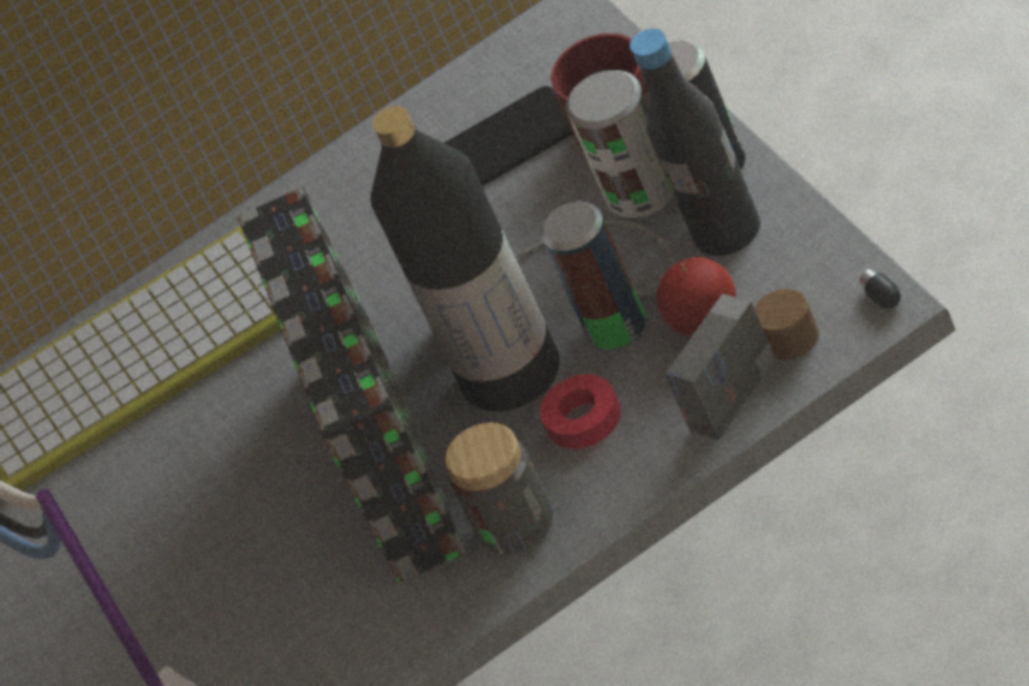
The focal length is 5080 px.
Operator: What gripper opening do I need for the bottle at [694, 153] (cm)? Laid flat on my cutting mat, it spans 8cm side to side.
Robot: 8cm
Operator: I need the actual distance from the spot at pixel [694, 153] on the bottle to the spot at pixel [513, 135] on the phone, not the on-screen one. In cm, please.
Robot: 40cm
